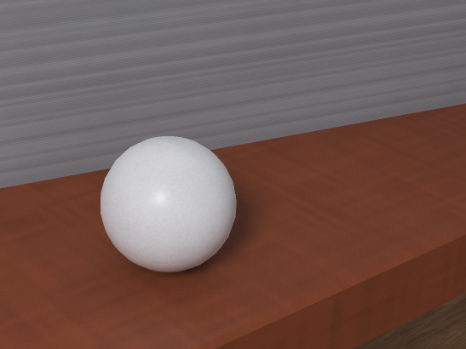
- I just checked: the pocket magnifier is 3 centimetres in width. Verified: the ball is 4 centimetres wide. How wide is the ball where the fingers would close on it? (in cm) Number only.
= 4
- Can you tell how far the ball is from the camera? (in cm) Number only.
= 31
